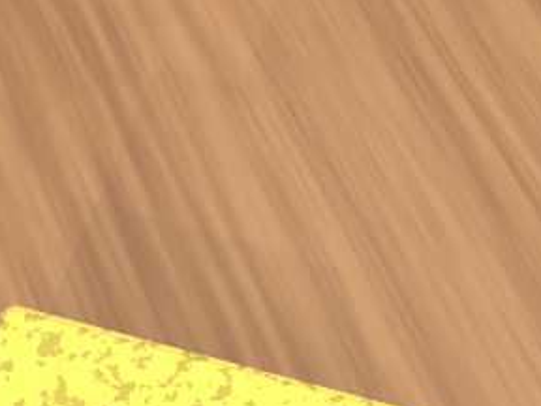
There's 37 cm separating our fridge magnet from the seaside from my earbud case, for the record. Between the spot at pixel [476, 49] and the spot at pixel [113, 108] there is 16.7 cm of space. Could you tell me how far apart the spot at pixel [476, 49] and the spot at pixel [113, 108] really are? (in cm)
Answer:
16.7 cm
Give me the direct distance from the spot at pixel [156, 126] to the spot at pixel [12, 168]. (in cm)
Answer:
6 cm
